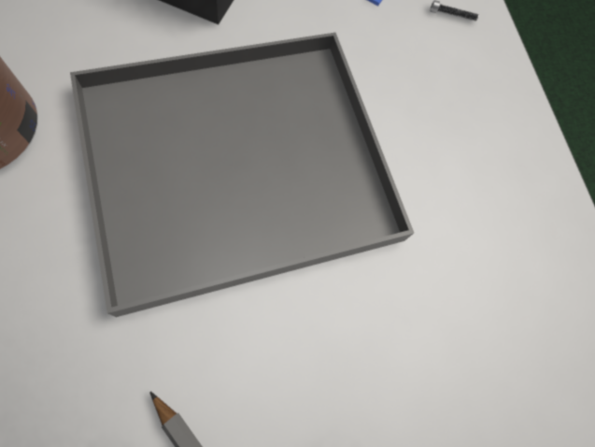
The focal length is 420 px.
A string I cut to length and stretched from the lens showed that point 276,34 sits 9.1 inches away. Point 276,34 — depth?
9.1 inches
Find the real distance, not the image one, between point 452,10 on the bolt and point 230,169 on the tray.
6.4 inches
